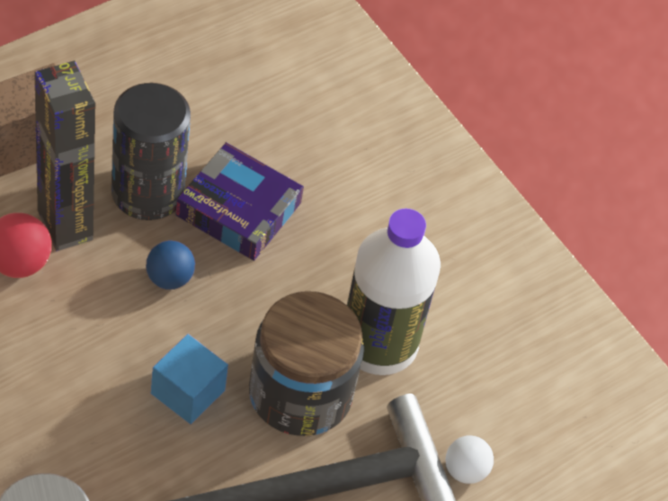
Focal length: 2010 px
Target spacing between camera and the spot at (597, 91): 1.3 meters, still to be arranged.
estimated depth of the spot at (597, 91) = 2.87 meters
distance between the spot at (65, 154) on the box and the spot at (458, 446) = 0.41 meters
